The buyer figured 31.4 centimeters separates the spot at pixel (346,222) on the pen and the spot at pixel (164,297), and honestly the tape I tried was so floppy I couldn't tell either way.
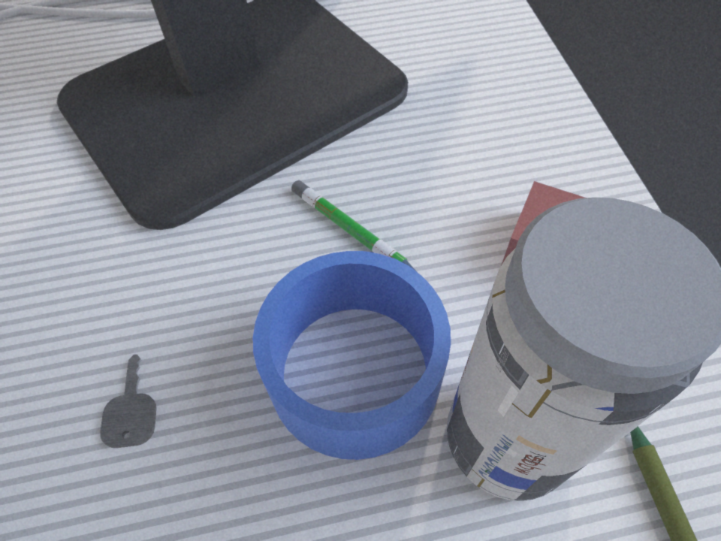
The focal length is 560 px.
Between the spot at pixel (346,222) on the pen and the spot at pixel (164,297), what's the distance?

A string stretched from the spot at pixel (346,222) on the pen to the spot at pixel (164,297) would measure 11.6 centimeters.

